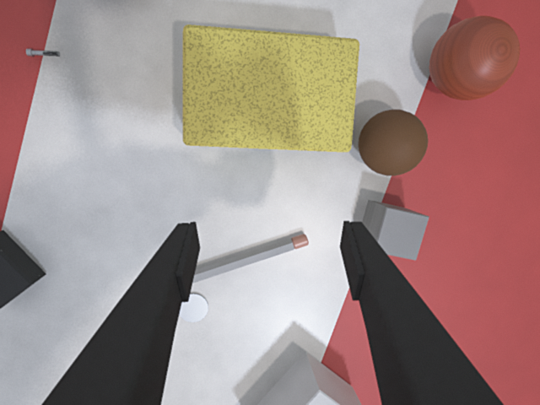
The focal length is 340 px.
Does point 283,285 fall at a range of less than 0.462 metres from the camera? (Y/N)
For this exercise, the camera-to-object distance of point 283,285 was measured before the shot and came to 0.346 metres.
Y.
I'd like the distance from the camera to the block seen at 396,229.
0.305 metres.
